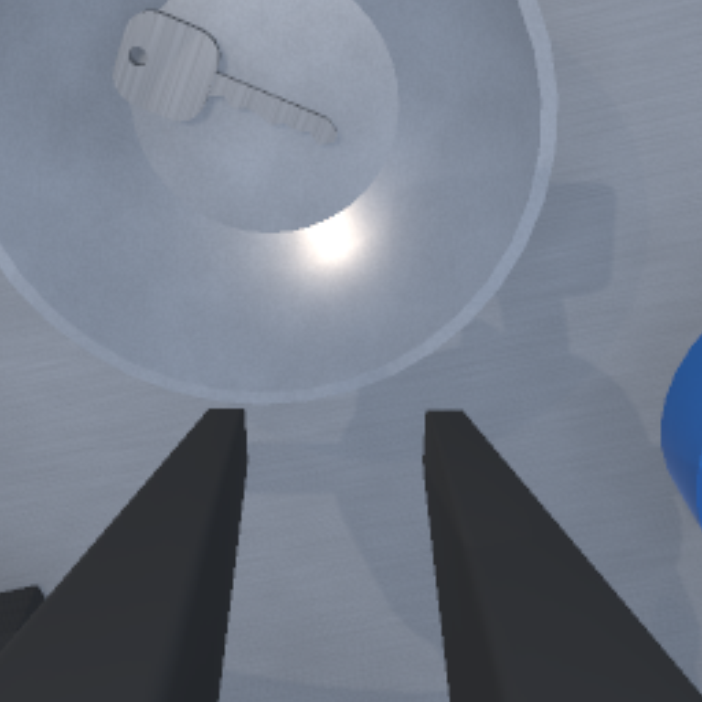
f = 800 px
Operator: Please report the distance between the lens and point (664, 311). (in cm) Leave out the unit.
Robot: 20.6
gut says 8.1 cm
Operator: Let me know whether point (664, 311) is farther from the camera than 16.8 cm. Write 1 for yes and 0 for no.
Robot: 1
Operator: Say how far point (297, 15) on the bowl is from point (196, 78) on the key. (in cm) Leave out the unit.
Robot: 2.5
